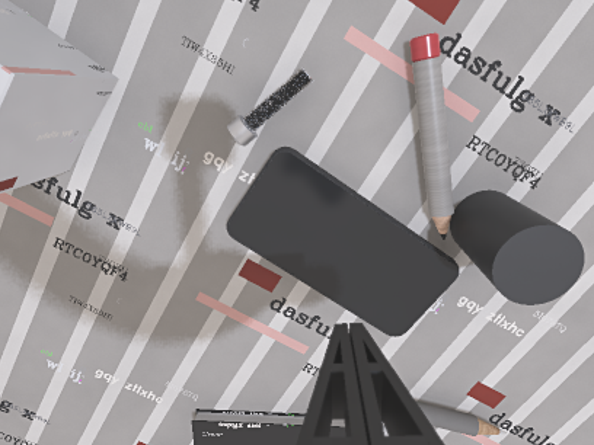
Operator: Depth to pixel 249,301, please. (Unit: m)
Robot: 0.253 meters.
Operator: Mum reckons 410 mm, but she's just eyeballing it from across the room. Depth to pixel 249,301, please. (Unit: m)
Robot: 0.253 meters.
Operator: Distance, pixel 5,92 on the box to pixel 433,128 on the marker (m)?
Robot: 0.191 meters.
